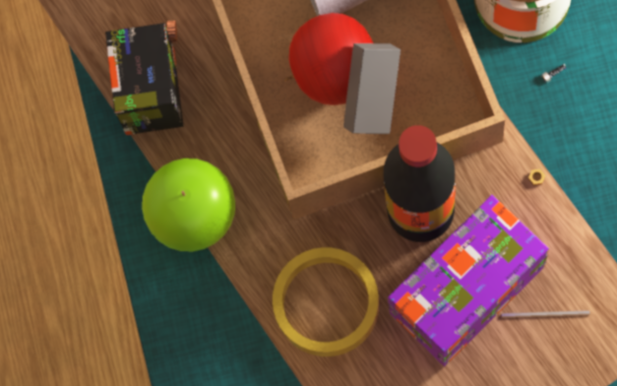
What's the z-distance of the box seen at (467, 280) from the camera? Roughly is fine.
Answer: around 2 m
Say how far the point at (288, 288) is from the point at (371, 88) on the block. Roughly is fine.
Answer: around 0.2 m
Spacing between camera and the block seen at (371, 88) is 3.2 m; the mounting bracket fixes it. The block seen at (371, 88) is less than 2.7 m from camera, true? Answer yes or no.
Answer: no
